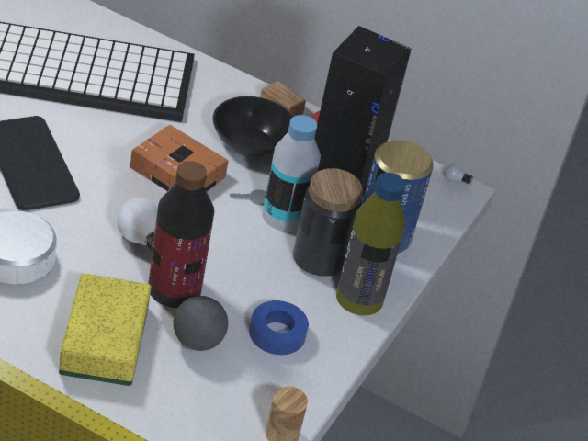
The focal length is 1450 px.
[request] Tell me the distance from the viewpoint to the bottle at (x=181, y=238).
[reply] 147 cm
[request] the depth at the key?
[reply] 169 cm
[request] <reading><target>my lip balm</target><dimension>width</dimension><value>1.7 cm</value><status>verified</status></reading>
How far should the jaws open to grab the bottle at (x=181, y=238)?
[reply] 6 cm
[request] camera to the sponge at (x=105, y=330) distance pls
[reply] 145 cm
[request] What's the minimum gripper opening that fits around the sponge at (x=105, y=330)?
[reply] 8 cm
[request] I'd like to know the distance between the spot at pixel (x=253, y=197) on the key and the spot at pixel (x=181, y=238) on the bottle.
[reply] 23 cm
